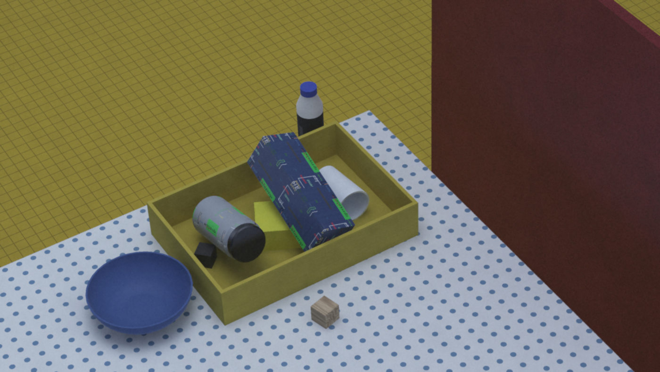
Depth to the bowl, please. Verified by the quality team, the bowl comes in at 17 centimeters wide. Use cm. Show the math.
Actual size ≈ 17.0 cm (your figure)
Edge pixels: (87, 302), (192, 283)
Size in the image = sqrt((192 - 87)^2 + (302 - 283)^2) = 107 px
Focal length ≈ 1720 px
Distance = focal length * actual size / size in the image = 1720 * 17.0 / 107 = 273.3 cm
